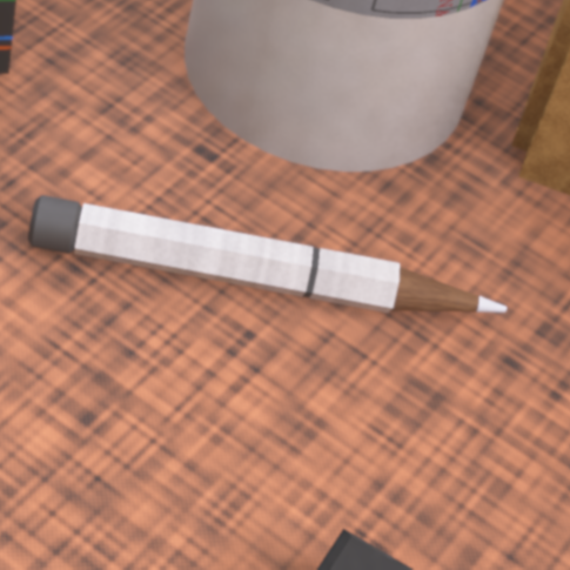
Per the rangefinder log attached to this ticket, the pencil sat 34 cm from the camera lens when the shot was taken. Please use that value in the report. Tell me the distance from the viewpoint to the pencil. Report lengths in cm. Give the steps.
Depth ≈ 34.0 cm (from the question)
Answer: 34.0 cm
